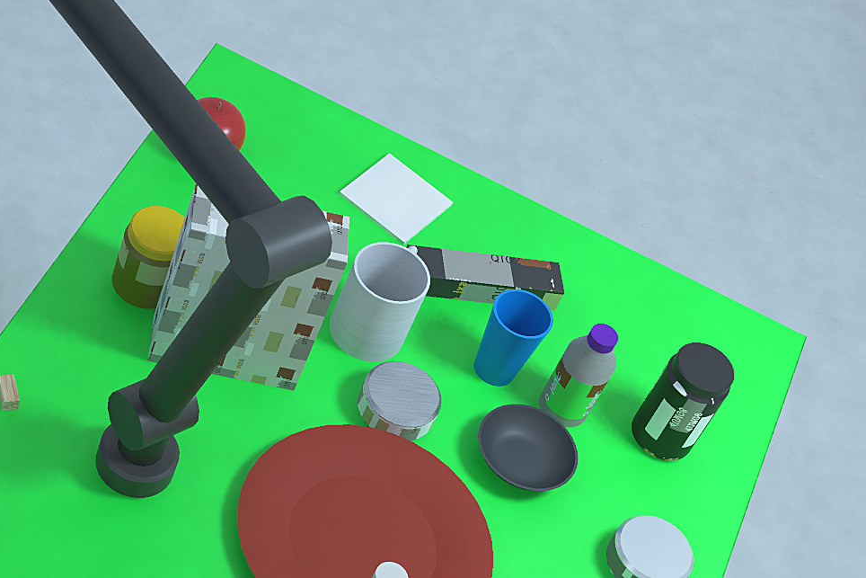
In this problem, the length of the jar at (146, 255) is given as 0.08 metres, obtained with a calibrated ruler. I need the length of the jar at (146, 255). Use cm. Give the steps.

Real size = 8.0 cm (your figure)
So the length is 8.0 cm.
